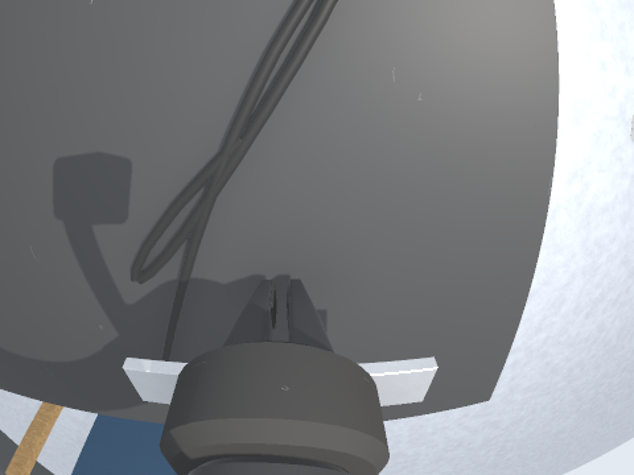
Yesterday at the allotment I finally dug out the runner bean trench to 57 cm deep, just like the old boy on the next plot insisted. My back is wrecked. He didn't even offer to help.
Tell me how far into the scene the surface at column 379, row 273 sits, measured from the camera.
17 cm

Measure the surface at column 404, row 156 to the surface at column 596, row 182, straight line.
128.5 cm

